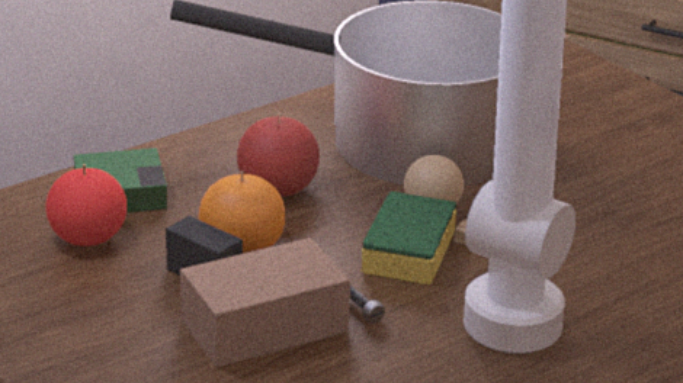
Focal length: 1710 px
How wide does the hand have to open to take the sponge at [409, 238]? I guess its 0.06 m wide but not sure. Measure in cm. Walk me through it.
Distance from the camera ~ 154.4 cm
Edges: (369, 230), (447, 244)
Span in pixels = sqrt((447 - 369)**2 + (244 - 230)**2) = 79 px
Real span = distance from the camera * span in pixels / focal length = 154.4 * 79 / 1710 = 7.1 cm
